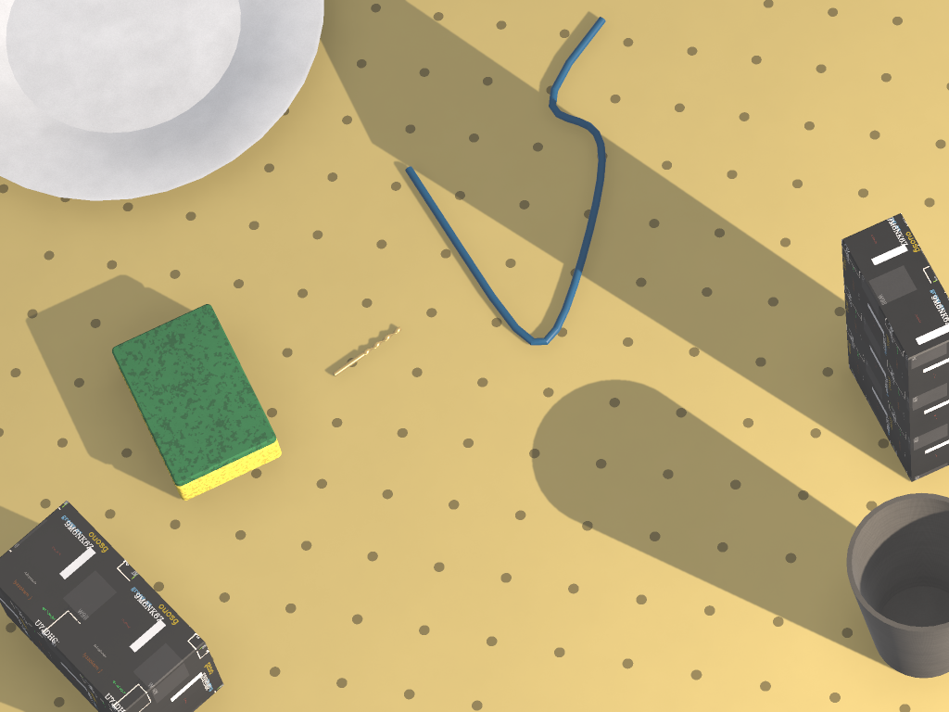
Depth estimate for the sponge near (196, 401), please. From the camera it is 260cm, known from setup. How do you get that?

Depth = 260.0 cm (given)
There's nothing to calculate: the depth is 260.0 cm.
